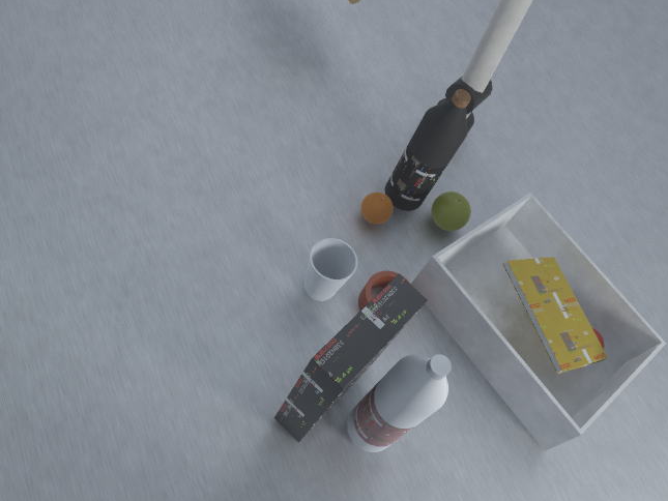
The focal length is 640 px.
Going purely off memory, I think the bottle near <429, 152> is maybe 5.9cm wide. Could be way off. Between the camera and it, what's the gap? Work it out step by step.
Physical size: about 8.5 cm
Edge pixels: (411, 138), (450, 159)
Size in the image = sqrt((450 - 411)^2 + (159 - 138)^2) = 44 px
Distance from the camera = focal length * physical size / size in the image = 640 * 8.5 / 44 = 123.6 cm
